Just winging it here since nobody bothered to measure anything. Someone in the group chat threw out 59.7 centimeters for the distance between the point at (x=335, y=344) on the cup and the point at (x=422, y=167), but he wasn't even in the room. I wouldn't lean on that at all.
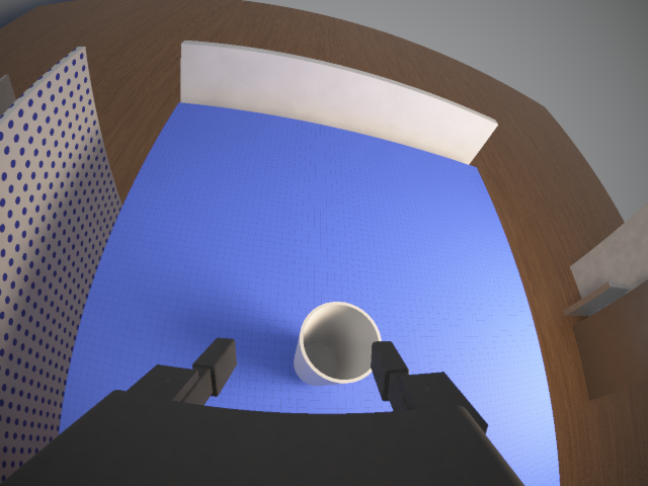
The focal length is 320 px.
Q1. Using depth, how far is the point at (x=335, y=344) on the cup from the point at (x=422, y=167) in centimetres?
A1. 43.6 cm

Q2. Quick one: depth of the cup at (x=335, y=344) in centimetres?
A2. 35 cm

